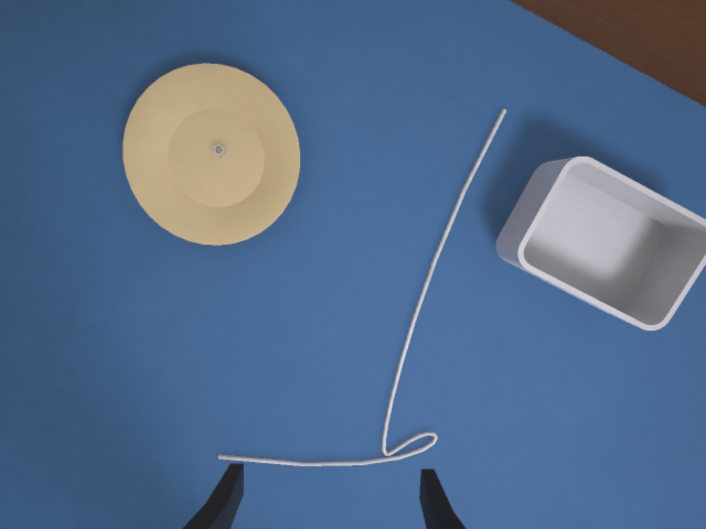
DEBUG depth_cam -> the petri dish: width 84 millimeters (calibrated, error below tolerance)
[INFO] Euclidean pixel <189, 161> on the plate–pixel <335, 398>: 273 millimeters
